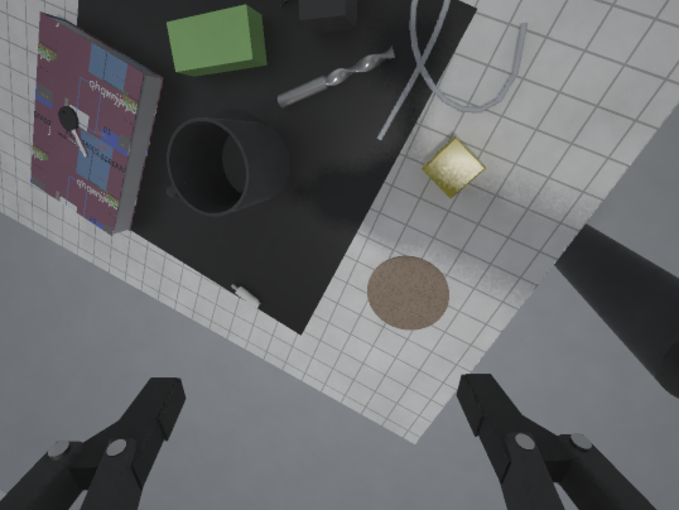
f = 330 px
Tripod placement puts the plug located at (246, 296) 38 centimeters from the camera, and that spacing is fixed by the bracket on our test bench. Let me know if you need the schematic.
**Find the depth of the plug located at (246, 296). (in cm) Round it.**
38 centimeters

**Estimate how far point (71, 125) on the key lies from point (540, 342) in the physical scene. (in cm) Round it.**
approx. 127 centimeters

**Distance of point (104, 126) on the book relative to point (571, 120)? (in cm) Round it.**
approx. 43 centimeters

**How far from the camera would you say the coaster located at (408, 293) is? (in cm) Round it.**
approx. 33 centimeters

